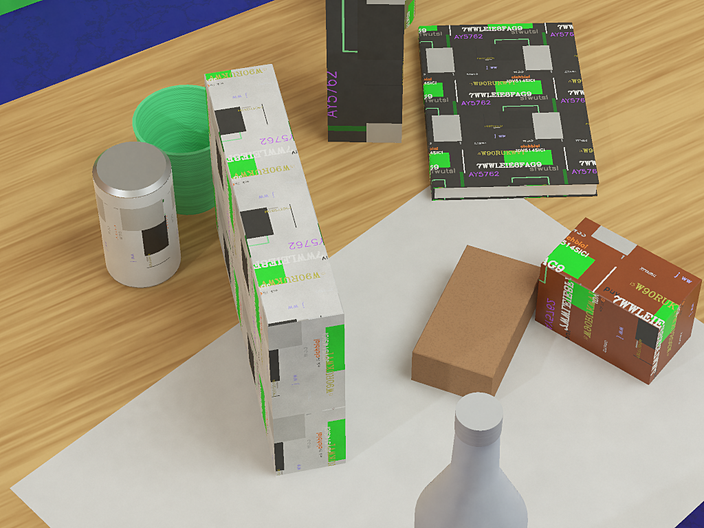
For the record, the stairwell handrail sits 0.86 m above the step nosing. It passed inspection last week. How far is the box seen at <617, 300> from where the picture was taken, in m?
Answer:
1.53
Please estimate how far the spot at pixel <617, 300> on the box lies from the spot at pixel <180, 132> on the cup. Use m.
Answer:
0.44
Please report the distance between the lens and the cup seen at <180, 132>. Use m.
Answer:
1.71
